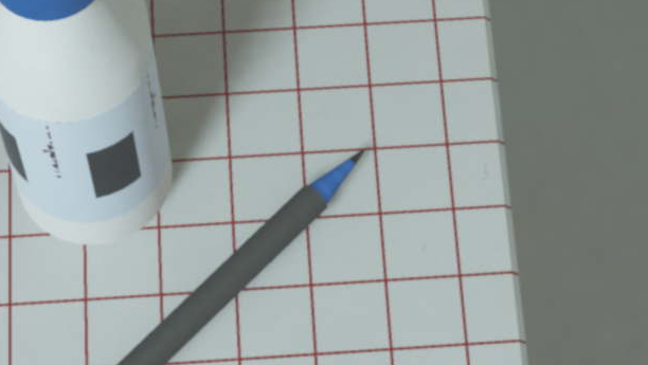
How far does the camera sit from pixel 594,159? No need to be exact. approximately 64 inches
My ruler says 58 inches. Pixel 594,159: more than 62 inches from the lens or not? no
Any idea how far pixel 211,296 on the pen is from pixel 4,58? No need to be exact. approximately 4 inches
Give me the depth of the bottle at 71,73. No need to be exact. approximately 21 inches
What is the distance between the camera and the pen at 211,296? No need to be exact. approximately 24 inches
